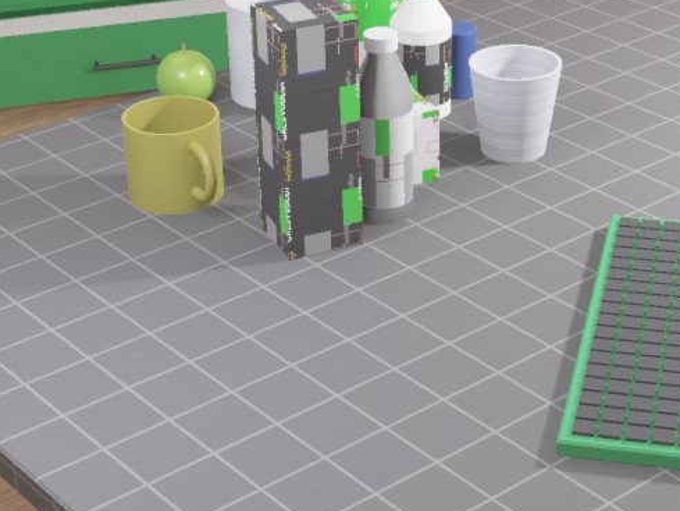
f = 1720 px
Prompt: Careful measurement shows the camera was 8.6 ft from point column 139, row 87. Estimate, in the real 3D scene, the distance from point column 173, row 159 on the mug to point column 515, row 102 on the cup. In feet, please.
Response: Straight line: 0.8 ft.

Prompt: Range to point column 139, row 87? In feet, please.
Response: No need to estimate: it's 8.6 ft.

